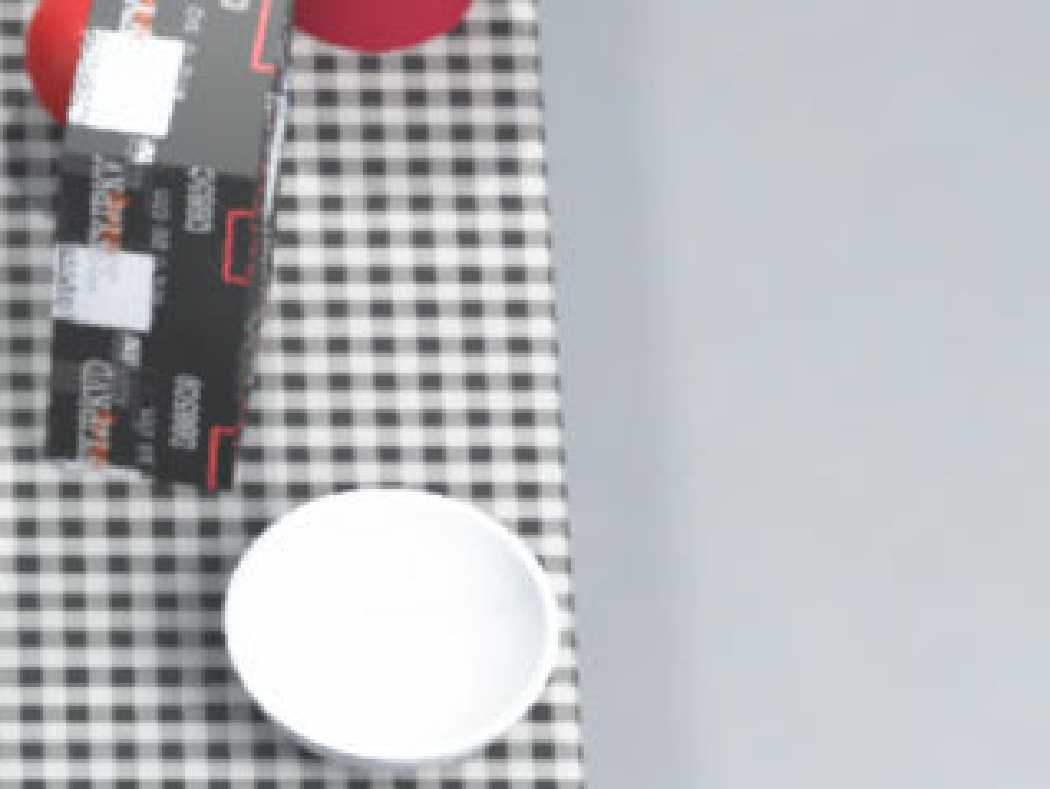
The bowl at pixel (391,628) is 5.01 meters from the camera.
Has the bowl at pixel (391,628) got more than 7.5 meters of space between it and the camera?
no
